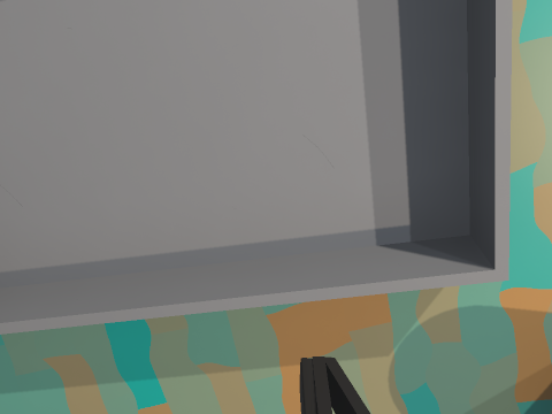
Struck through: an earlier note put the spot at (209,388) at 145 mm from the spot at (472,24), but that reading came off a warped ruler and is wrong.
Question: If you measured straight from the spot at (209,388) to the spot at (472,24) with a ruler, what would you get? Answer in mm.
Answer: Just about 227 mm.

